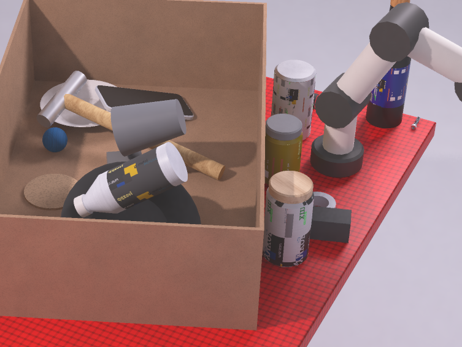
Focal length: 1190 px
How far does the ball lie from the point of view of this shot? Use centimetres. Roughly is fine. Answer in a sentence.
The camera is 187 centimeters from the ball.

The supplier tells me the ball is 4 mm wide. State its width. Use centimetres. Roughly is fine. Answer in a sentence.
4 mm can't be right. It looks like about 4 centimeters.

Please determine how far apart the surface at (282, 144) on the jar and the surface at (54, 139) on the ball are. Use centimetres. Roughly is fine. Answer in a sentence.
They're about 36 centimeters apart.

